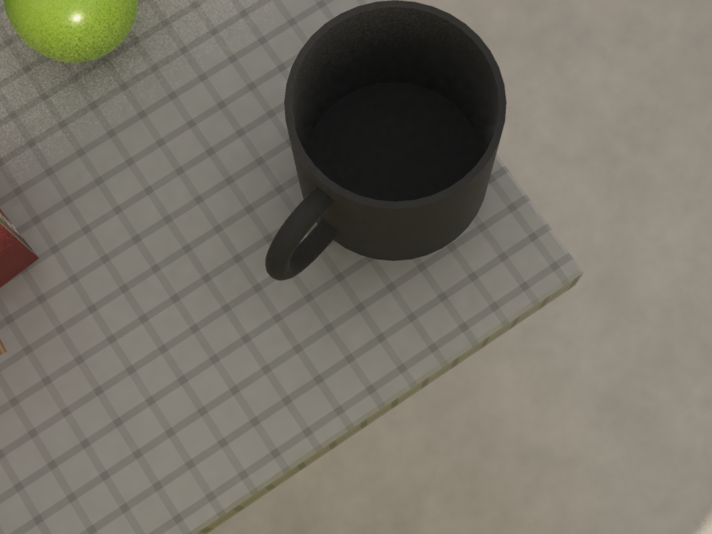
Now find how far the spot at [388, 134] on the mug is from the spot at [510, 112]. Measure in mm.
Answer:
790
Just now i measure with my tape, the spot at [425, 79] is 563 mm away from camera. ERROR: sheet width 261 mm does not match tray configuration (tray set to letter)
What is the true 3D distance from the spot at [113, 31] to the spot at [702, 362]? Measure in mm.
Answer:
877
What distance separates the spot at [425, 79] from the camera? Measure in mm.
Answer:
563
